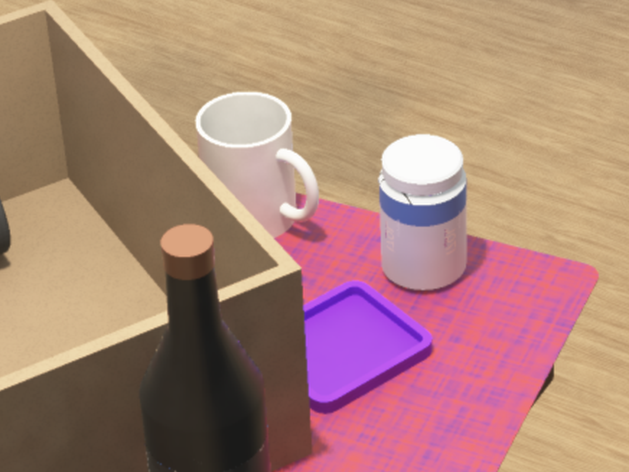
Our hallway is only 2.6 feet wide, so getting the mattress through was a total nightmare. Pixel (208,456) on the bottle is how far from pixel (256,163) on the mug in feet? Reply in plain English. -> Around 1.4 feet, point to point.
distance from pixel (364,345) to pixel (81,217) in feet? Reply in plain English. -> roughly 0.9 feet
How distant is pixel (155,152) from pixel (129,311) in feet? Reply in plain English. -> My estimate is 0.5 feet.
